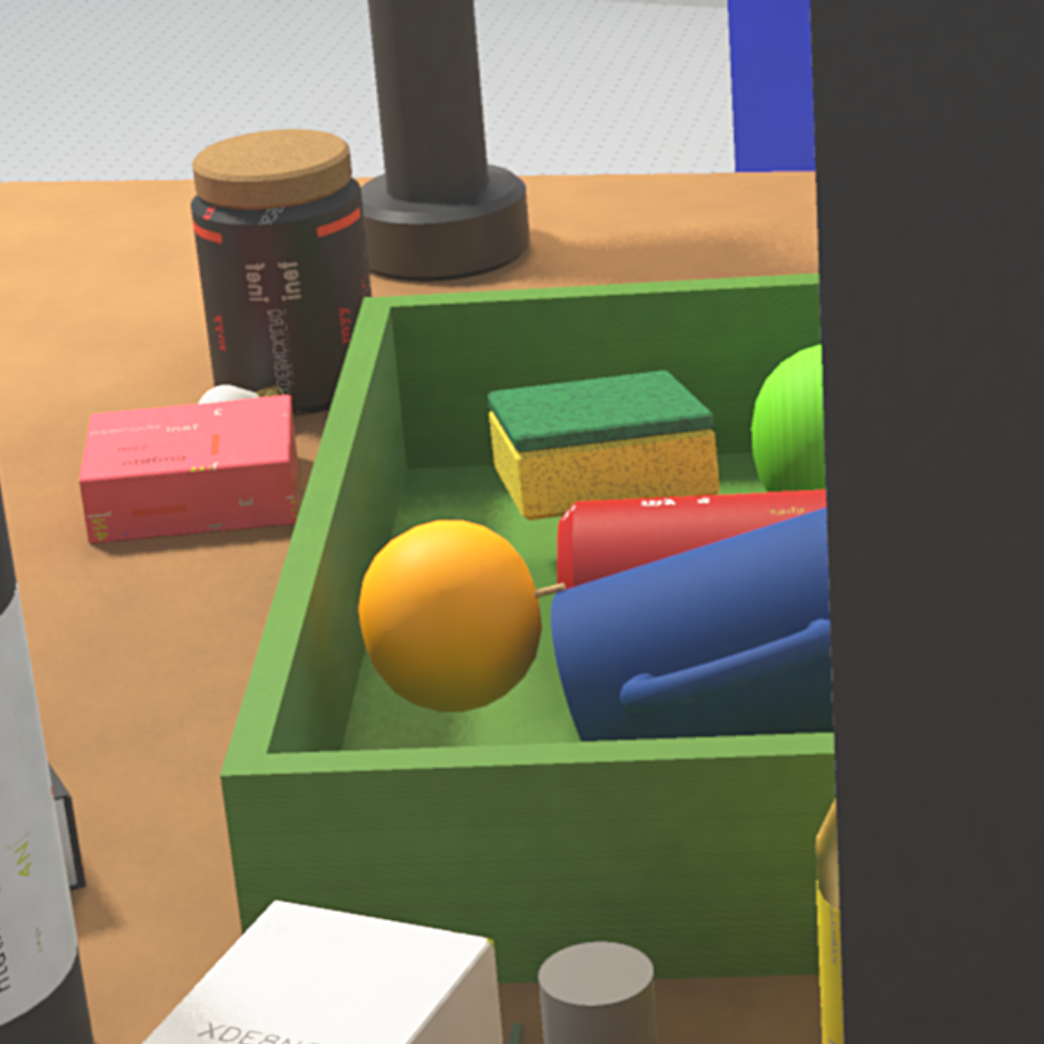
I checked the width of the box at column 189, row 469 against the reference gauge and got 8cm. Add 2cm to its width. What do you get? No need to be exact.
10cm.
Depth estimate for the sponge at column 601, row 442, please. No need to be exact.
96cm.
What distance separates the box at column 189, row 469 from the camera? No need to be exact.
110cm.
